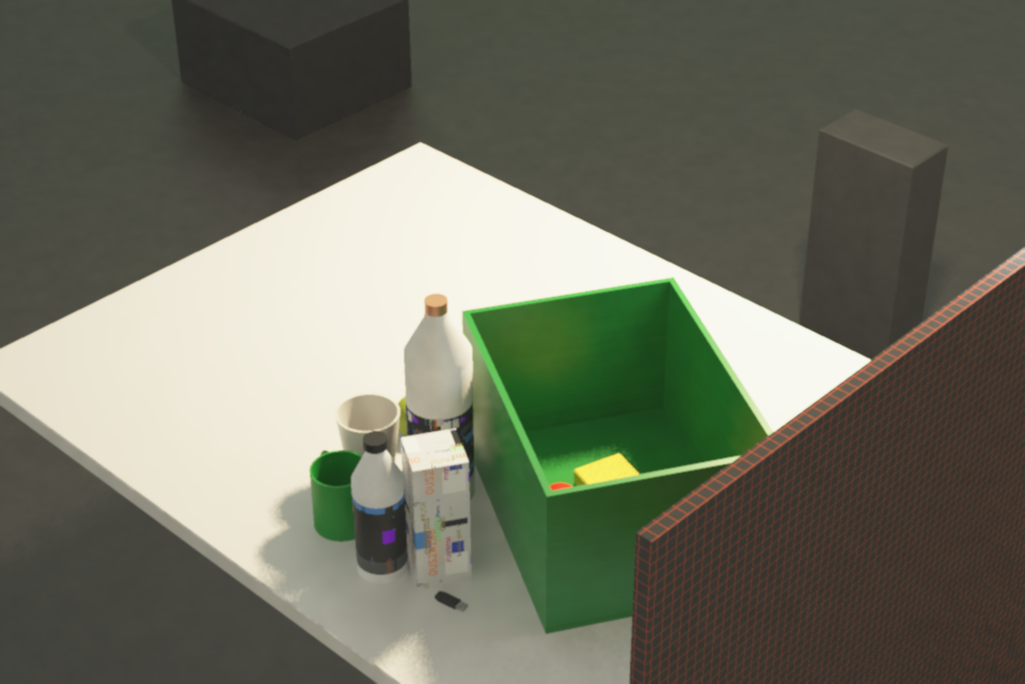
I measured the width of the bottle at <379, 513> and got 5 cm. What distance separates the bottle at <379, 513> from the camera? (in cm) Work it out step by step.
Physical size = 5.0 cm (from the question)
Opposite edges: (353, 508), (404, 505)
Size in the image = √((404 - 353)² + (508 - 505)²) = 51 px
Focal length ≈ 1840 px
Distance = focal length × physical size / size in the image = 1840 × 5.0 / 51 = 180.4 cm
